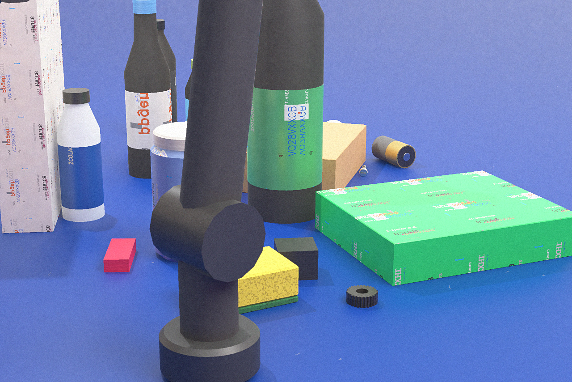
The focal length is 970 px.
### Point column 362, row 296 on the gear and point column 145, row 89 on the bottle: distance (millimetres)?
492 mm.

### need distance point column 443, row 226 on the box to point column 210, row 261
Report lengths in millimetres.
341 mm.

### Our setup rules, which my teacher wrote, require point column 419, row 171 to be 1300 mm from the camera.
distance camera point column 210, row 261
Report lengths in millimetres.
703 mm.

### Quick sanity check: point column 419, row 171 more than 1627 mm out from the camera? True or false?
False.

